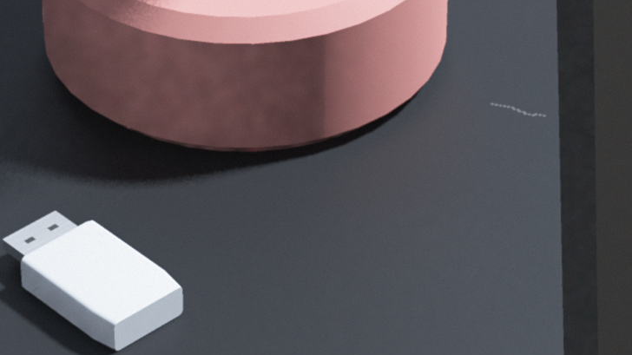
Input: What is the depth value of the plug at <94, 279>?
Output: 623 millimeters
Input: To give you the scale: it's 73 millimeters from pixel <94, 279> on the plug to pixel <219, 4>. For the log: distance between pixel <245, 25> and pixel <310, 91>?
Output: 23 millimeters
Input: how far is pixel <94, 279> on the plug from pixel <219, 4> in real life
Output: 73 millimeters
